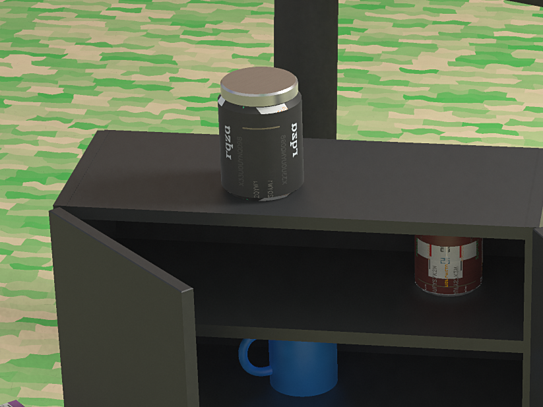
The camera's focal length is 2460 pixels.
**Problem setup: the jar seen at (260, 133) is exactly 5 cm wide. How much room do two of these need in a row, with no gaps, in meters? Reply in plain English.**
That comes to 0.1 m.

